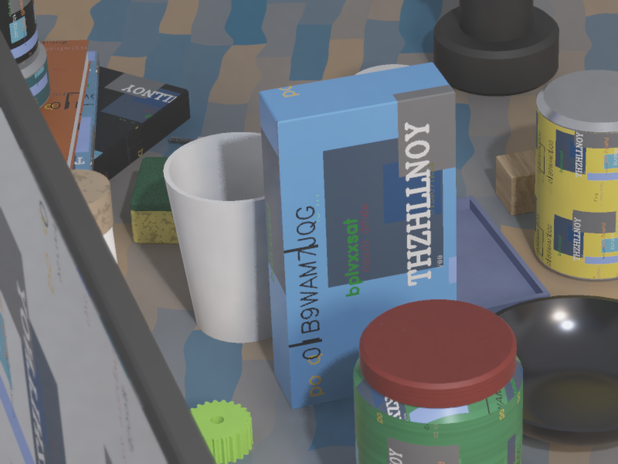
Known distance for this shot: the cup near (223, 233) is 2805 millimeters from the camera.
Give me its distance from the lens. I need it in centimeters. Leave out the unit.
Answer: 280.5
